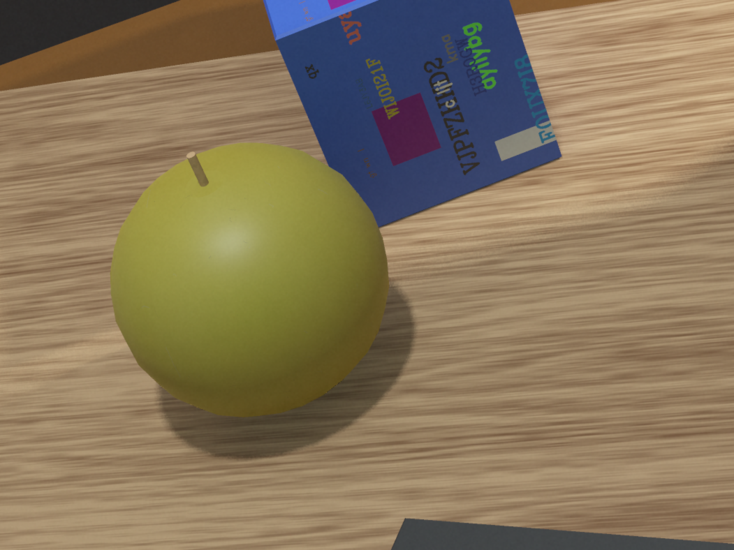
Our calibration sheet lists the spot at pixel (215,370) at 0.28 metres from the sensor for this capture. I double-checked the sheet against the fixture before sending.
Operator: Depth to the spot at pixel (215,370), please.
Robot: 0.28 metres
